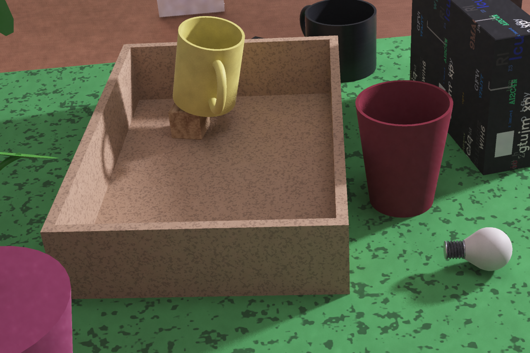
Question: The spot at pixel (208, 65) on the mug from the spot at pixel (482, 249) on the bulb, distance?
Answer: 352 millimetres

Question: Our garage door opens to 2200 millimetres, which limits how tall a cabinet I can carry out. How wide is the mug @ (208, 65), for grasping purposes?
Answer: 71 millimetres

